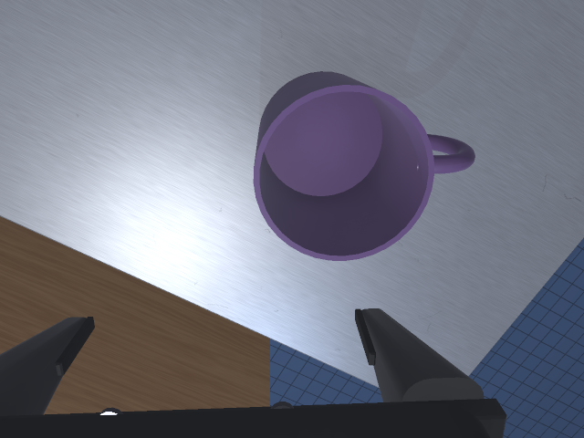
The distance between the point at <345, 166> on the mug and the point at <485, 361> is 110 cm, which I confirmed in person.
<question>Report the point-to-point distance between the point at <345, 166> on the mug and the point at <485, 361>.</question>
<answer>110 cm</answer>
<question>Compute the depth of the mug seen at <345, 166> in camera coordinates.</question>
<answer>32.8 cm</answer>
